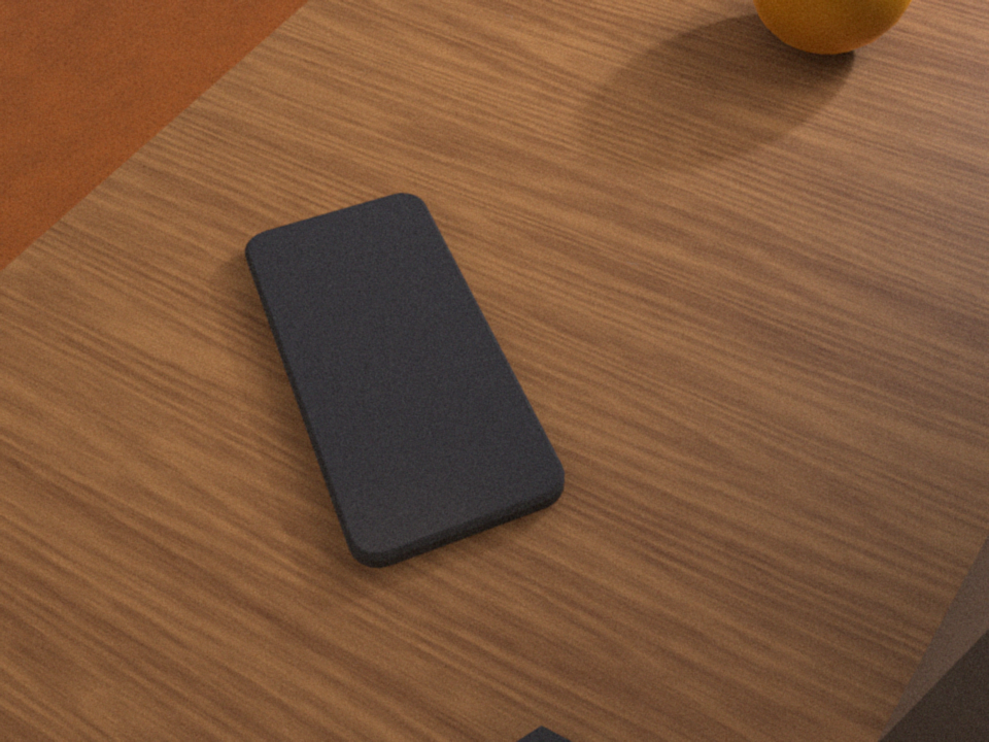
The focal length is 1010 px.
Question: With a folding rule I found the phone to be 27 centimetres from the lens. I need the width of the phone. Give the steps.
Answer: Distance = 27.0 cm (as stated)
Edge pixels: (298, 408), (495, 338)
Size in pixels = √((495 - 298)² + (408 - 338)²) = 209 px
Actual size = distance × size in pixels / focal length = 27.0 × 209 / 1010 = 5.6 cm
